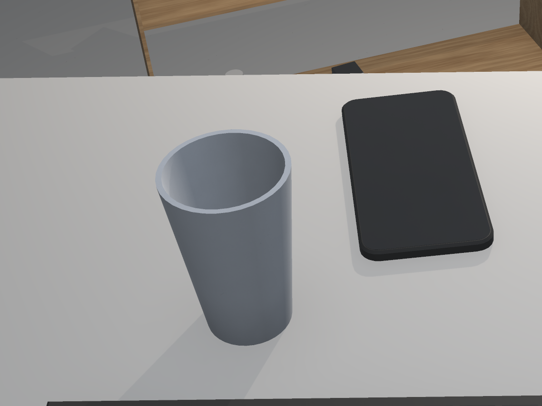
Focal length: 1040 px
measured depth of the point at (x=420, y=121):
66 cm
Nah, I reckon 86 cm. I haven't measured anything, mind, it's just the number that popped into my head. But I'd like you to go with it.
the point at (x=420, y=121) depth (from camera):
66 cm
